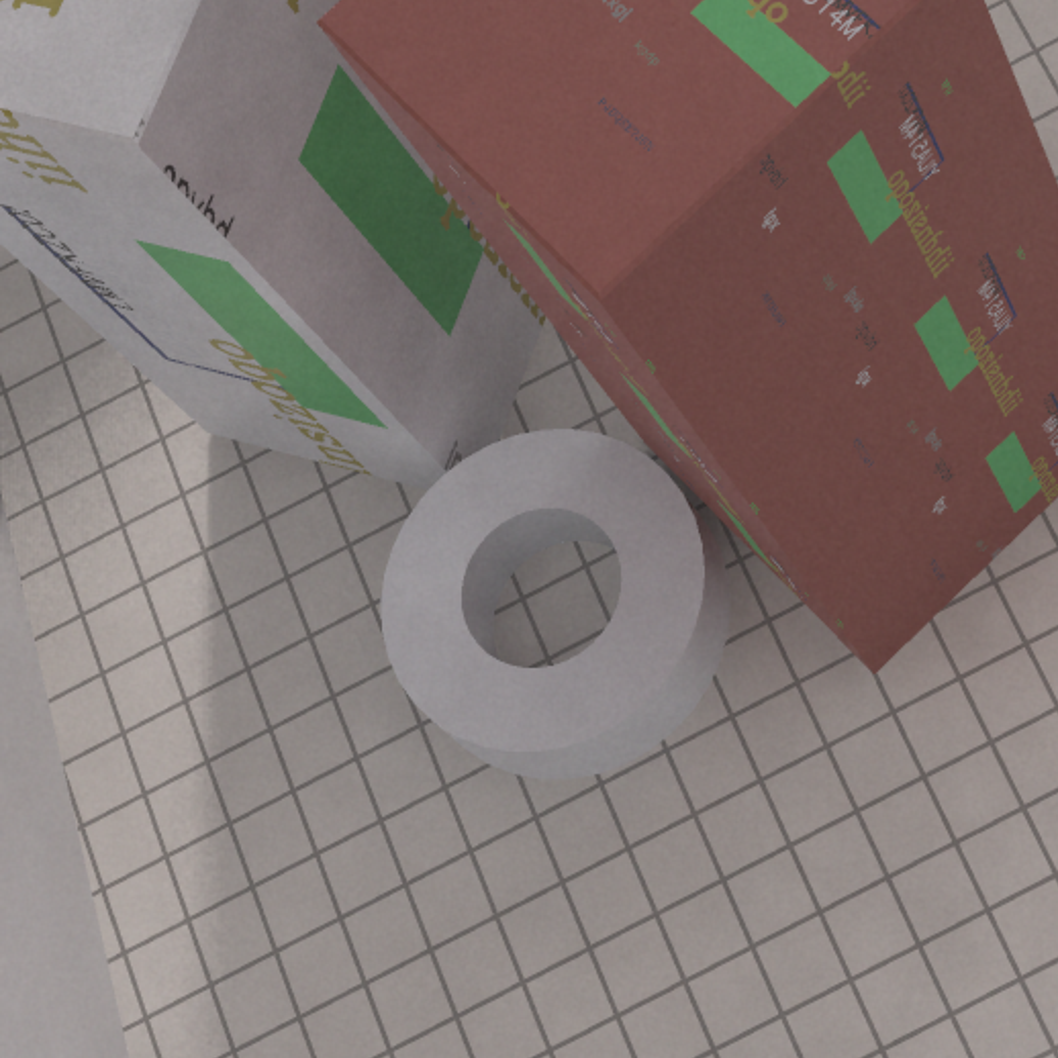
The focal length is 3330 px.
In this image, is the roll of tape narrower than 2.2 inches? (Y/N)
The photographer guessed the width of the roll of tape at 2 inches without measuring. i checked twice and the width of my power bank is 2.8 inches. N
